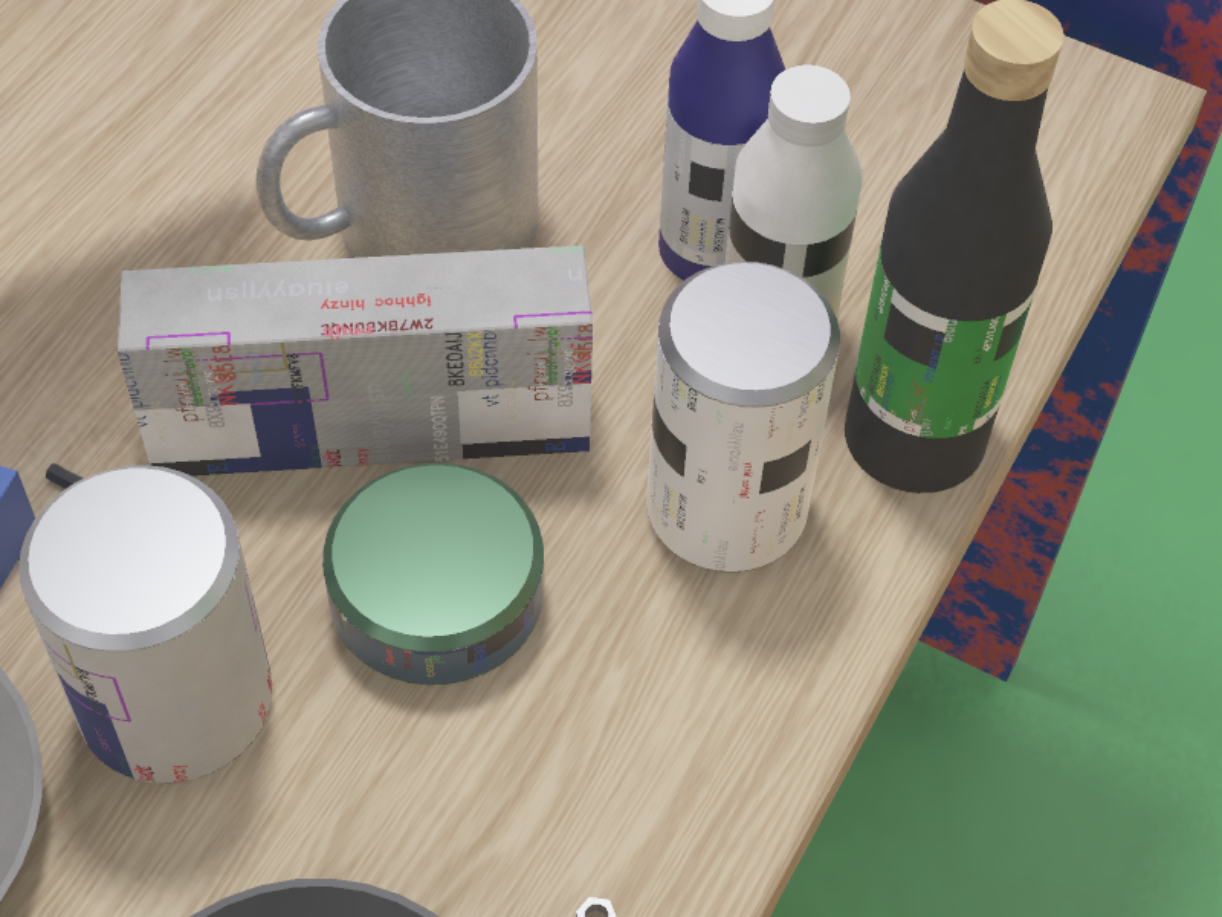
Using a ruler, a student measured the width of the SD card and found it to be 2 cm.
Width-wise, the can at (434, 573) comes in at 8.3 cm.
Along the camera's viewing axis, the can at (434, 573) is 78.3 cm out.
